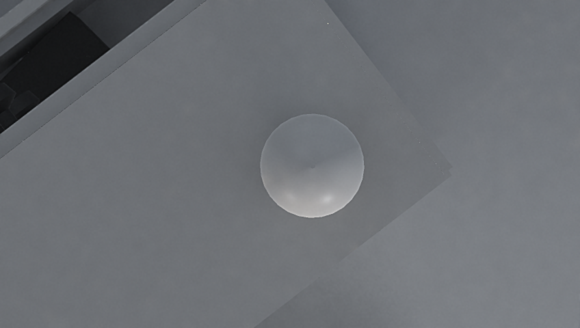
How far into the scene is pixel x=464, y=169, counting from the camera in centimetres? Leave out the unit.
144.9
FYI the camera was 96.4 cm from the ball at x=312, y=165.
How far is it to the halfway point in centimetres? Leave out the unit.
48.2
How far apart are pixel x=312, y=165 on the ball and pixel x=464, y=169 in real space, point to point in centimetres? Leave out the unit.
49
